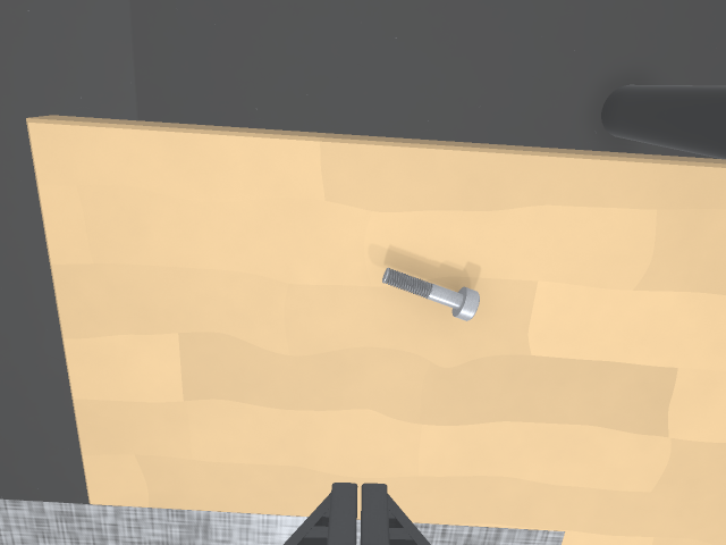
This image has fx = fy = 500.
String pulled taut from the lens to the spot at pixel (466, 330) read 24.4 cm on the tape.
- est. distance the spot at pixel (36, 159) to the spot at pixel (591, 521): 33.9 cm
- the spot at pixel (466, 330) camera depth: 24.4 cm
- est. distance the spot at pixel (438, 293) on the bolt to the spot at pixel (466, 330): 3.1 cm
